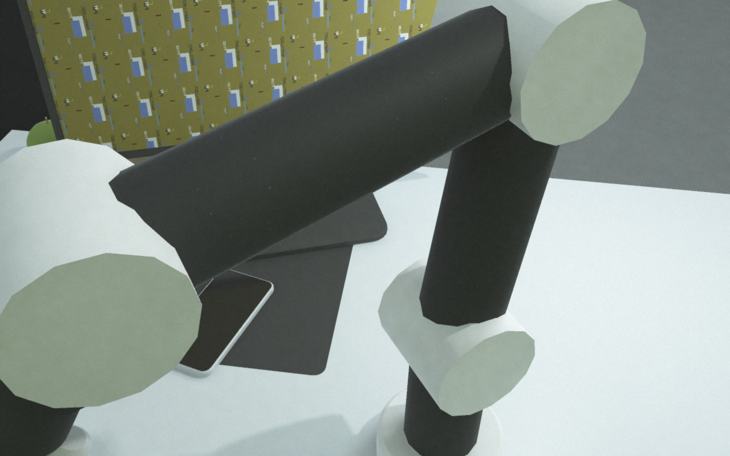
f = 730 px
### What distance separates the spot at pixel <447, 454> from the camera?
63.9 centimetres

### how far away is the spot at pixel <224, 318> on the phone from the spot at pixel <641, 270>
51.1 centimetres

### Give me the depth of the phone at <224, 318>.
81.2 centimetres

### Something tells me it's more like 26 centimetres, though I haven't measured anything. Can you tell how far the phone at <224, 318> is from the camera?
81.2 centimetres

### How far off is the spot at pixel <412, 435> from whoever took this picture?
64.6 centimetres

